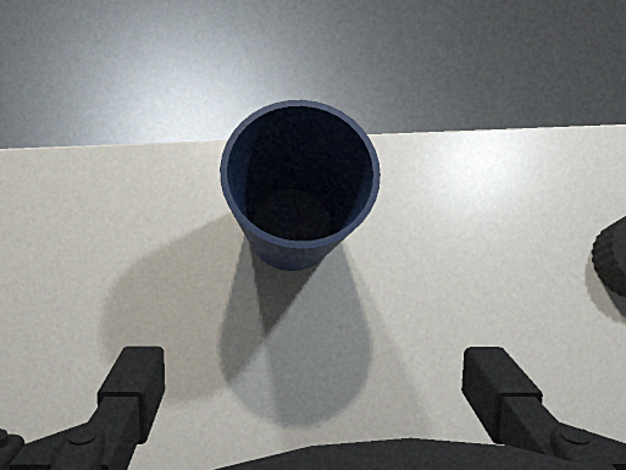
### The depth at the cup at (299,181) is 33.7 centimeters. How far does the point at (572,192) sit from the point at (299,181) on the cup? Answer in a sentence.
The distance from the point at (299,181) on the cup to the point at (572,192) is 15.4 centimeters.

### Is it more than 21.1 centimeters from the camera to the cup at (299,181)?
yep

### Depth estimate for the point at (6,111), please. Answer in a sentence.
Relative to the camera, the point at (6,111) sits at a depth of 121.4 centimeters.

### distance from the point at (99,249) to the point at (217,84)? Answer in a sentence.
Measured in 3D, the distance from the point at (99,249) to the point at (217,84) is 98.9 centimeters.

